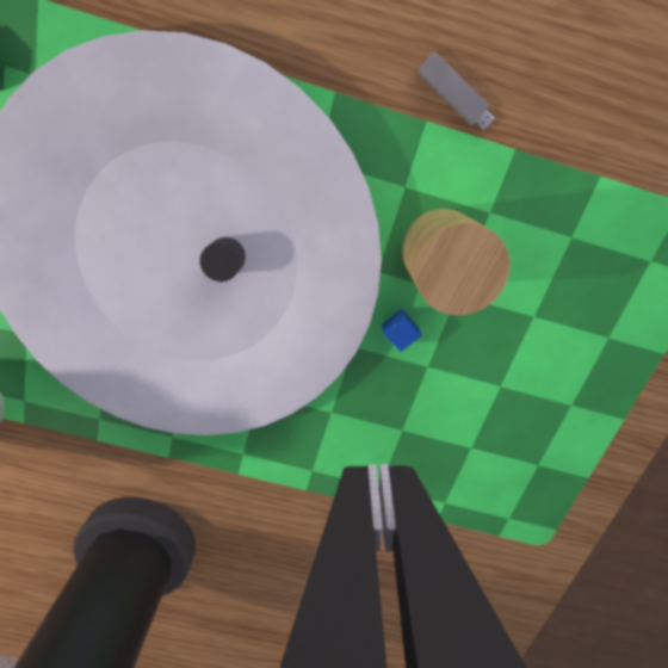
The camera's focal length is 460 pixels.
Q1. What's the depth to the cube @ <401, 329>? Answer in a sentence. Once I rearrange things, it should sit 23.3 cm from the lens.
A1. That's 28.4 cm.

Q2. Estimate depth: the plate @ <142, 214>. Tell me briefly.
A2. 27.4 cm, roughly.

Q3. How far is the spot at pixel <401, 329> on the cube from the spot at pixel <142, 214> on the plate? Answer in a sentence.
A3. The distance is about 16.9 cm.

